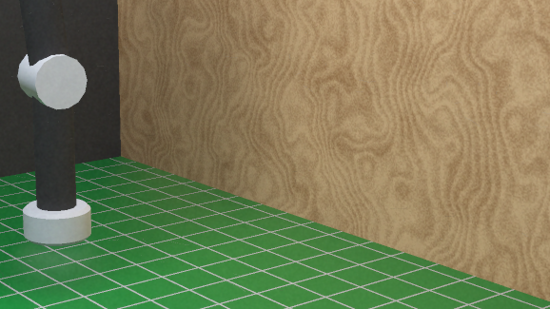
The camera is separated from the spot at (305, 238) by 114.5 cm.
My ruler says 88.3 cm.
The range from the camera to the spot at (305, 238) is 88.3 cm.
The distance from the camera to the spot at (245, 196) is 99.4 cm.
